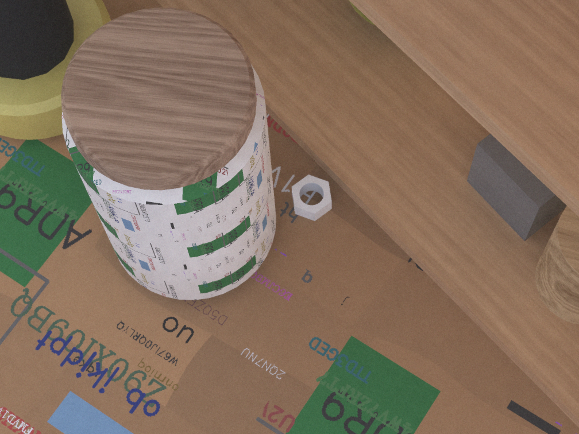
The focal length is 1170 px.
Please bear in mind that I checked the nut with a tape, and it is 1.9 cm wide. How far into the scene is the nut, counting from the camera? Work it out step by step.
Physical size = 1.9 cm (given)
Endpoints: (292, 200), (330, 194)
Apparent size = √((330 − 292)² + (200 − 194)²) = 38 px
Depth = focal length × physical size ÷ apparent size = 1170 × 1.9 ÷ 38 = 58.5 cm
